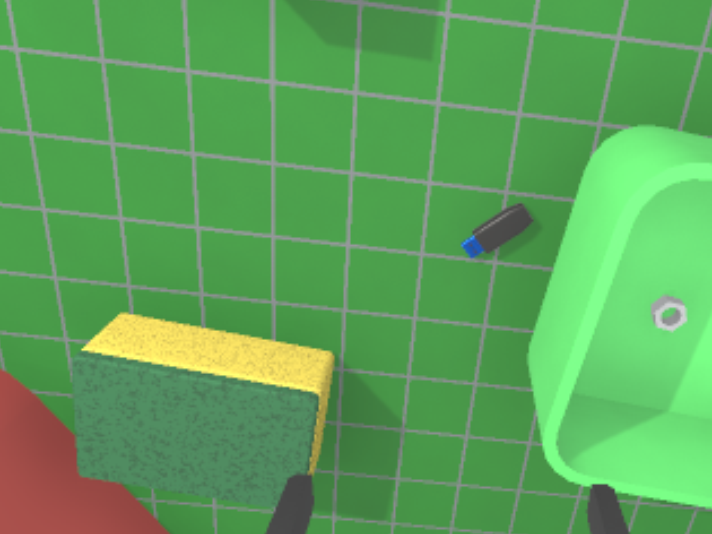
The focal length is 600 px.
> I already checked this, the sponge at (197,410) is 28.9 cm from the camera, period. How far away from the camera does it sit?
The camera is 28.9 cm from the sponge at (197,410).
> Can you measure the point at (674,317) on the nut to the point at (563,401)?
8.5 cm
